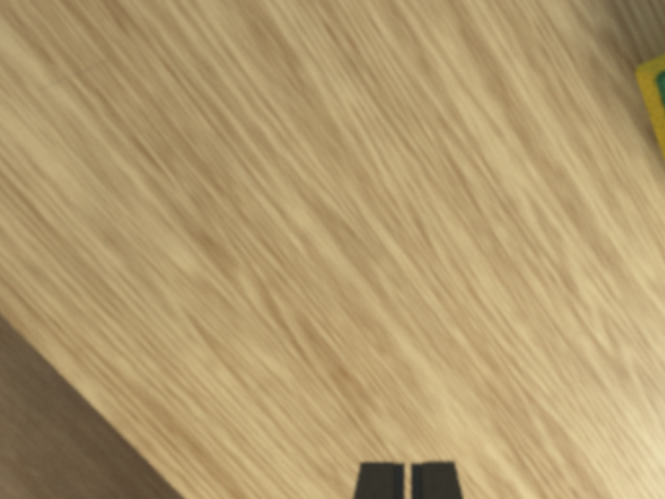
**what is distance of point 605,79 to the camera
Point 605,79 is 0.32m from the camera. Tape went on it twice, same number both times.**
0.32m

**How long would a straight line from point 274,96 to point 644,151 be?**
0.156m

